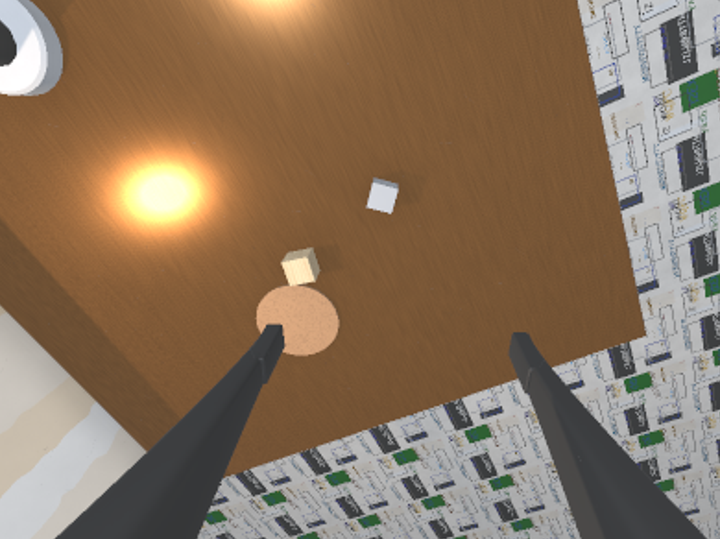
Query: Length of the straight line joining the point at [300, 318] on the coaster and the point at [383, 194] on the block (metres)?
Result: 0.195 m
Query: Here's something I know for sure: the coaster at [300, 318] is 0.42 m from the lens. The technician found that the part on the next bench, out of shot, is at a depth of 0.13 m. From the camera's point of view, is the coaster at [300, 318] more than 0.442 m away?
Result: no
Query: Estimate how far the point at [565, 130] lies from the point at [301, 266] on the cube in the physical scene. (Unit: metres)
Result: 0.285 m
